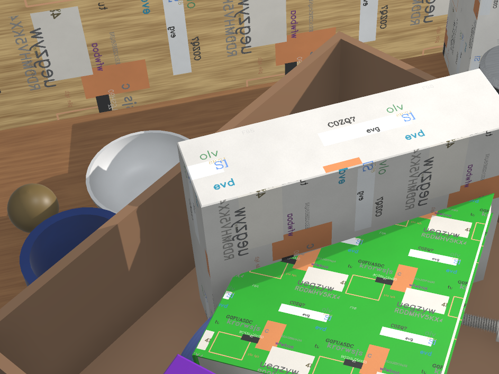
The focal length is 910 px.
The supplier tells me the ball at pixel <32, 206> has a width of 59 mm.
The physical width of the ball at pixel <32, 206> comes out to 59 mm.
